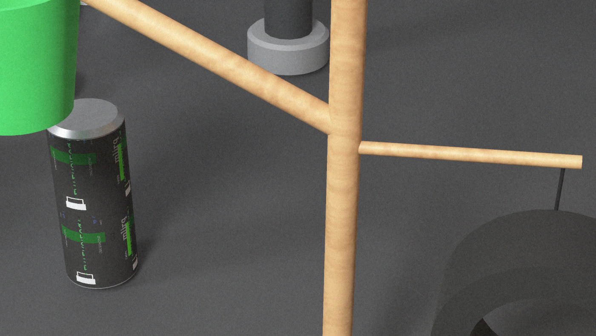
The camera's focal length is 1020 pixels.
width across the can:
0.052 m.
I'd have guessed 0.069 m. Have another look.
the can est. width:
0.052 m.
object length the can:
0.139 m.
